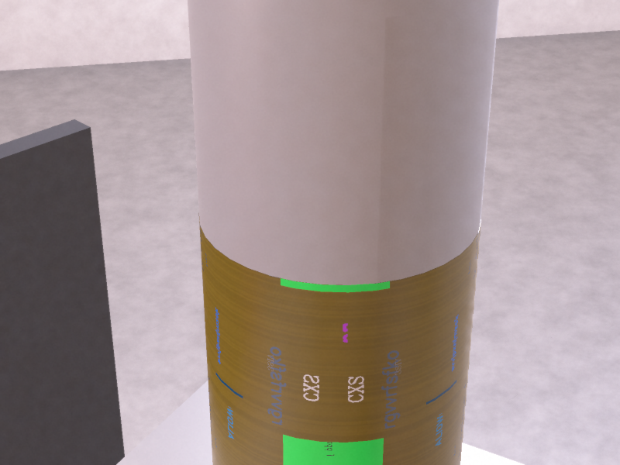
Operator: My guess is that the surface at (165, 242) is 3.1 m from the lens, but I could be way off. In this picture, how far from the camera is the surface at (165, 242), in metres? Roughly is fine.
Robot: roughly 2.71 m
